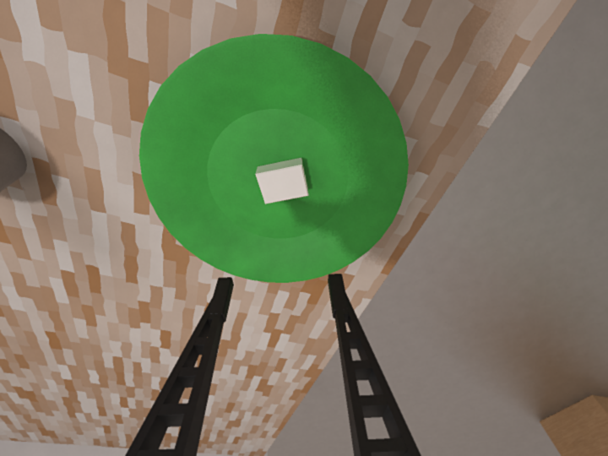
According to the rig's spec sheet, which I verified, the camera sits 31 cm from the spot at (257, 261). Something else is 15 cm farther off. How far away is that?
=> 46 cm
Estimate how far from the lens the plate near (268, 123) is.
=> roughly 23.3 cm
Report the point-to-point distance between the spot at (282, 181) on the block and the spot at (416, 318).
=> roughly 145.7 cm
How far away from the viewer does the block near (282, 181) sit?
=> roughly 24.4 cm
